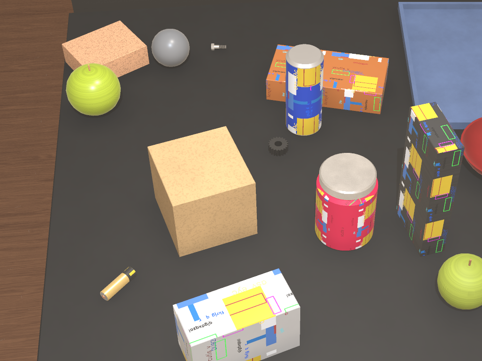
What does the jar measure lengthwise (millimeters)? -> approx. 128mm
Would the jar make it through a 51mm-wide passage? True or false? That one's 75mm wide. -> false
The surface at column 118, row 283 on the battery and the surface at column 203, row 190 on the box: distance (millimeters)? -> approx. 157mm
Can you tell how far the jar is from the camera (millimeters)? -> approx. 1109mm
